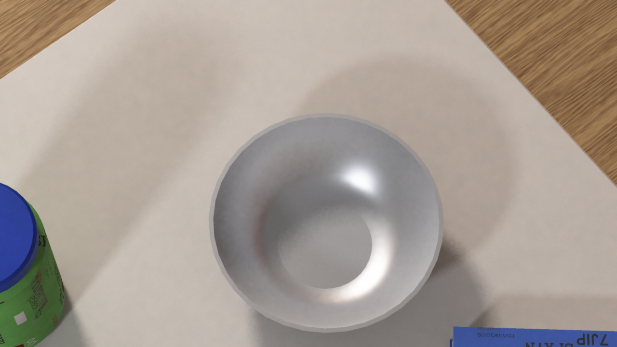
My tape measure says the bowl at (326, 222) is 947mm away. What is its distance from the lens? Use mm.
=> 947mm
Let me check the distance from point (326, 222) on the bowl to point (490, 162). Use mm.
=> 94mm
